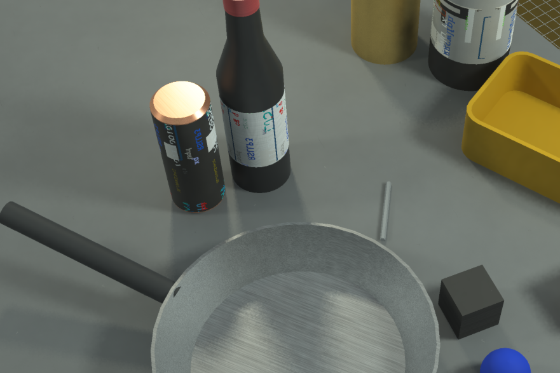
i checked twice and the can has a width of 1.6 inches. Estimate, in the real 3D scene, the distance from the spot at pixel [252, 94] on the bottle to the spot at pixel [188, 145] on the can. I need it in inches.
About 2.3 inches.
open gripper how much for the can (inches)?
1.6 inches.
